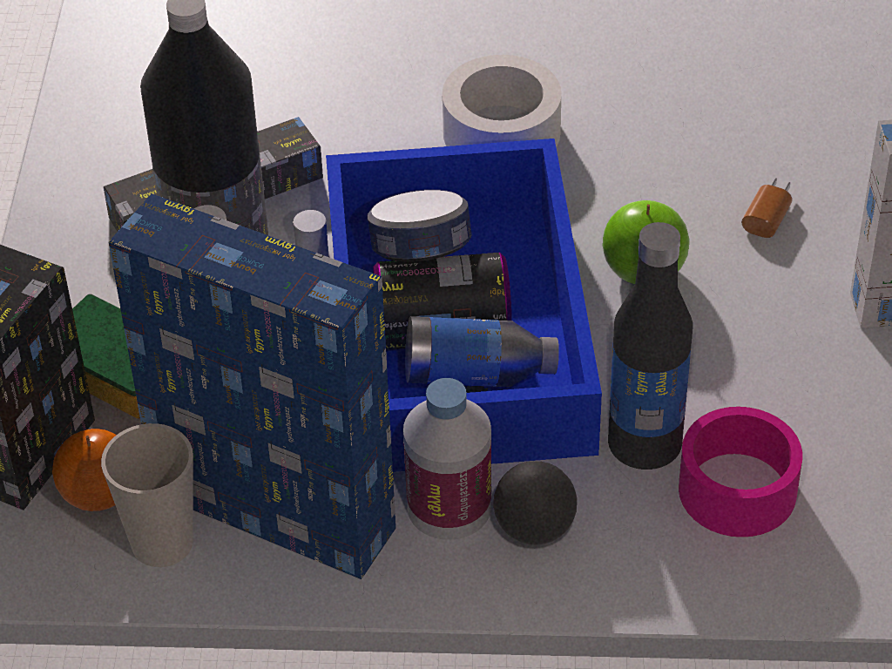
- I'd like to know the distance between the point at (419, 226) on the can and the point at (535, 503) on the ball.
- Straight line: 0.9 ft.
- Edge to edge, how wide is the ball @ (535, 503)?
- About 0.2 ft.
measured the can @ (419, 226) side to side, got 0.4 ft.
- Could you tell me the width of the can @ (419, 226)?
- 0.4 ft wide.
